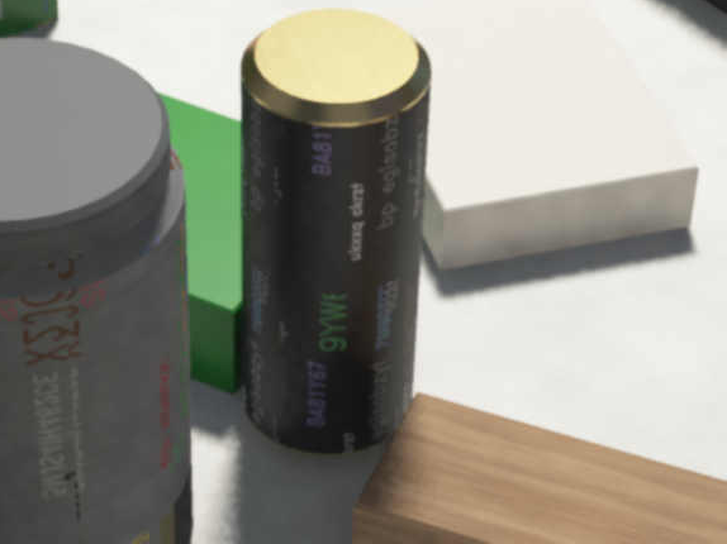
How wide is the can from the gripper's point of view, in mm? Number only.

52

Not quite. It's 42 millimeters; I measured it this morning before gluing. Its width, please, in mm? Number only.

42

